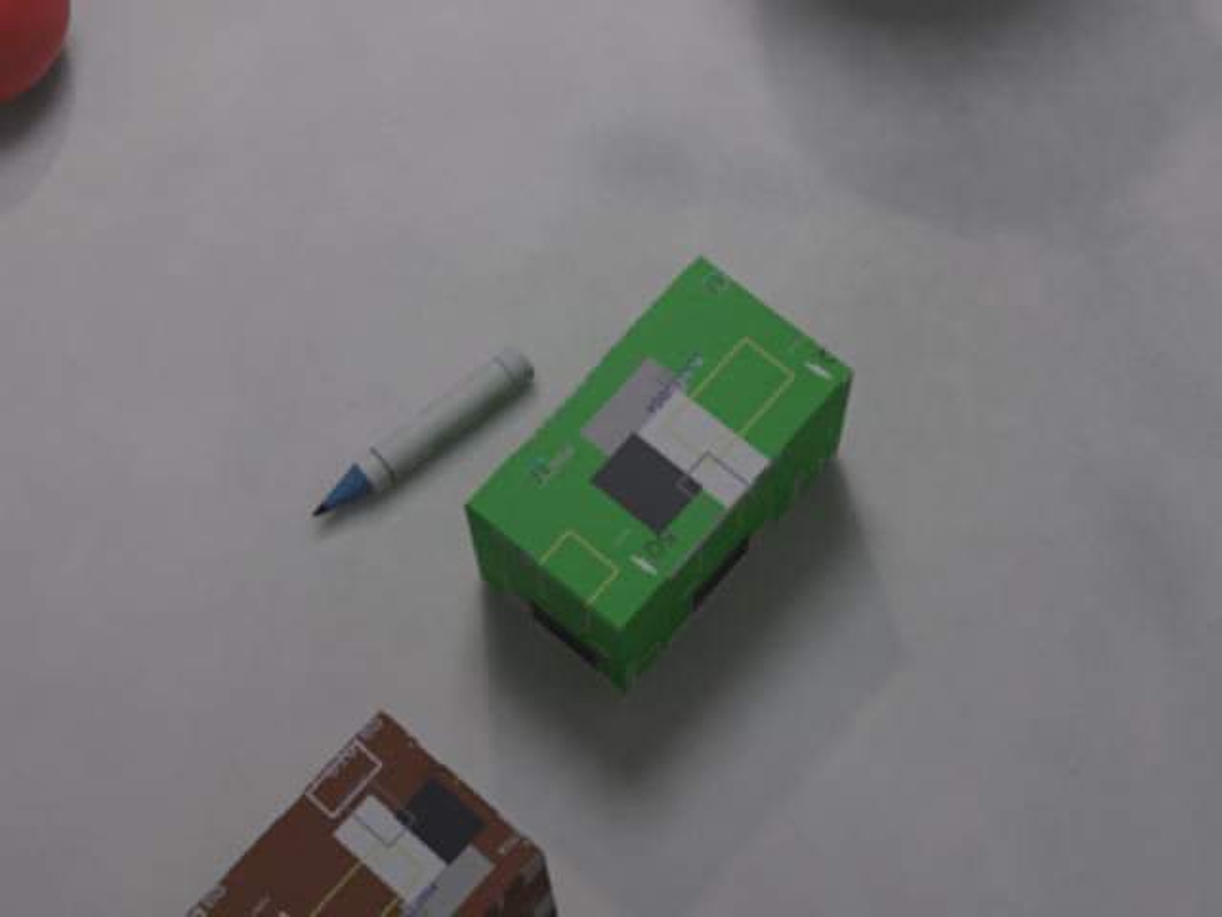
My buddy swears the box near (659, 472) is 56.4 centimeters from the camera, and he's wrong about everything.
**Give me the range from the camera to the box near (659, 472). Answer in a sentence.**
The camera is 75 centimeters from the box near (659, 472).

